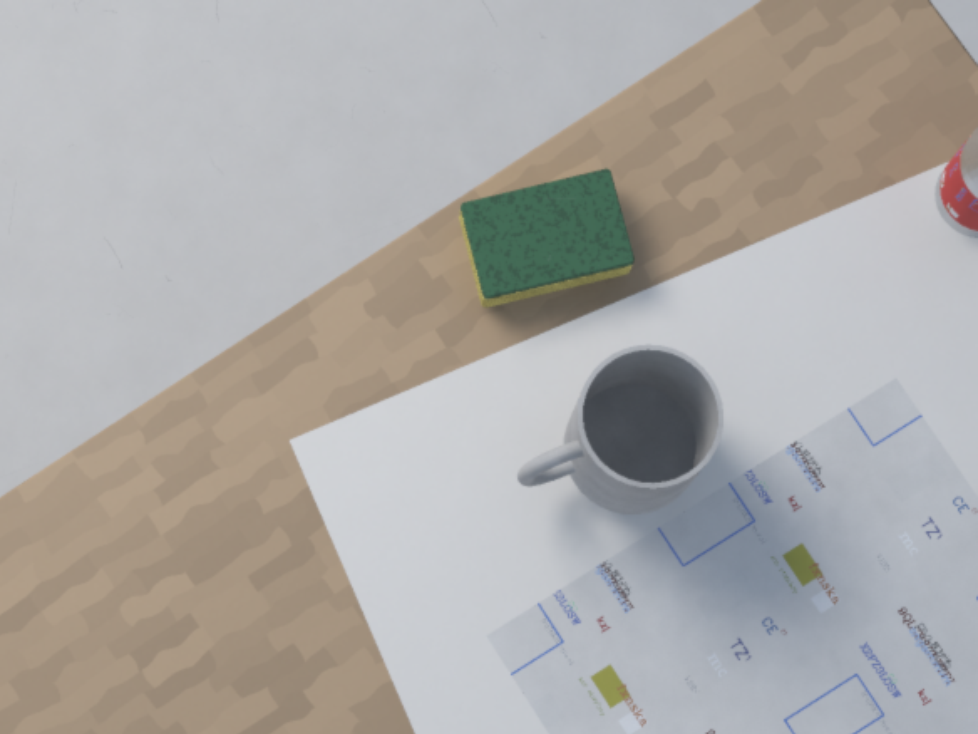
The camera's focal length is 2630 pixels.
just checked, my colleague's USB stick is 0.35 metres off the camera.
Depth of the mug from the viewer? ~1.6 metres
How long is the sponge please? ~0.1 metres
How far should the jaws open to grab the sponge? ~0.06 metres
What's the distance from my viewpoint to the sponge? ~1.6 metres
